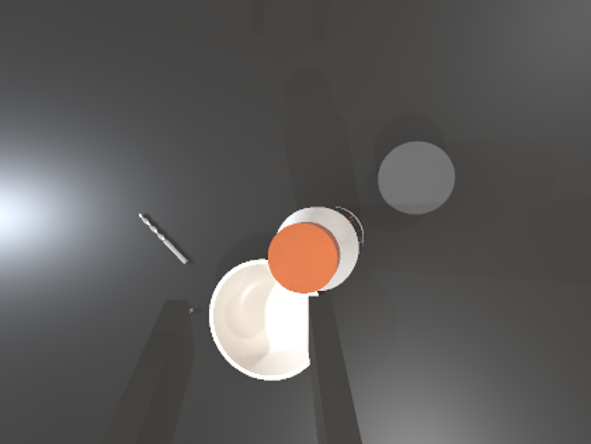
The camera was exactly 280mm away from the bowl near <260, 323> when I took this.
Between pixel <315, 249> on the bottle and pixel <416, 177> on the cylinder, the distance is 104mm.
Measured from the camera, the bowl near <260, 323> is 280mm away.
